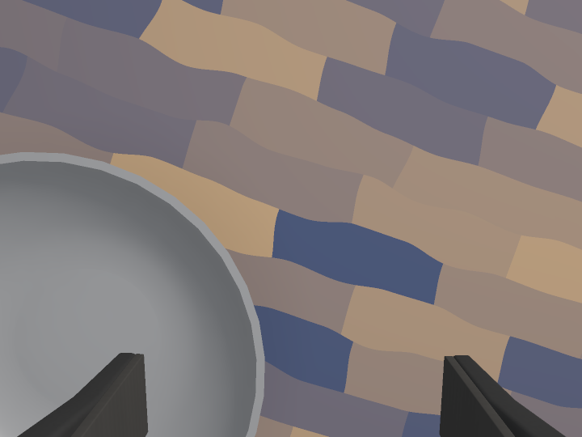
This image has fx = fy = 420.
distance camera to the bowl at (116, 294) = 18.4 cm.
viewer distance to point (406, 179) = 19.3 cm.
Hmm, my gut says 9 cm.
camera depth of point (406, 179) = 19.3 cm.
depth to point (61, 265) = 18.2 cm.
